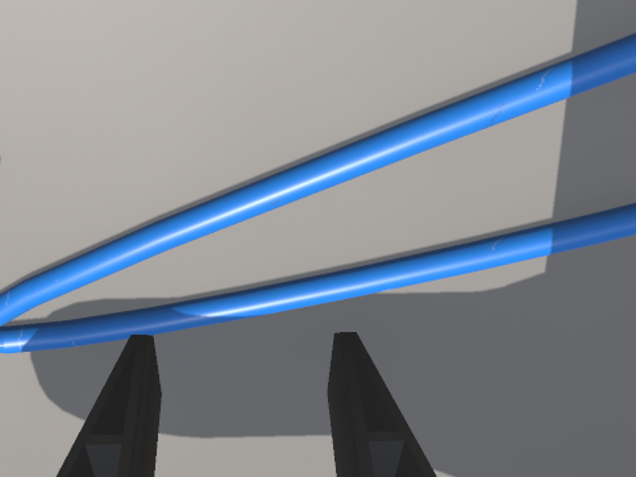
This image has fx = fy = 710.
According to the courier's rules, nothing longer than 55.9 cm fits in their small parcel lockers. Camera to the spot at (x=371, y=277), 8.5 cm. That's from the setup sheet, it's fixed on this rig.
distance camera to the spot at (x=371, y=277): 8.5 cm
